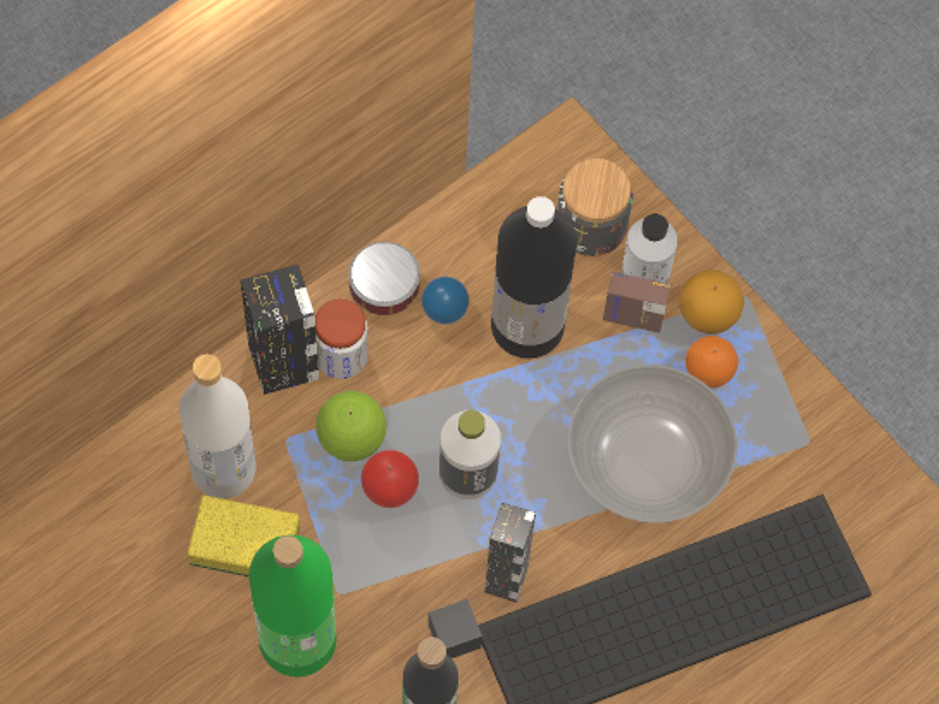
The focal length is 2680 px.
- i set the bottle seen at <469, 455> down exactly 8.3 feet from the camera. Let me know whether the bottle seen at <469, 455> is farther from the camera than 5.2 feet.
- yep
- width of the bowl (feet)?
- 0.5 feet
